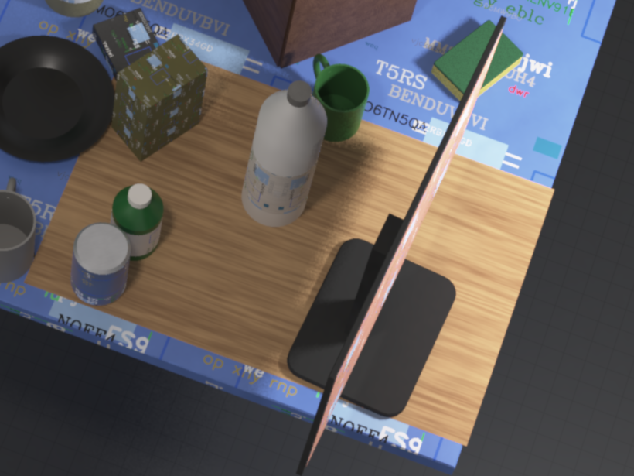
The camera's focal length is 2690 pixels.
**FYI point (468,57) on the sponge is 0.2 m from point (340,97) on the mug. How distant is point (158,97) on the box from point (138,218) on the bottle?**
0.17 m

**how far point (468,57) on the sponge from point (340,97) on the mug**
0.2 m

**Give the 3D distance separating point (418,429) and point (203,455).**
0.88 m

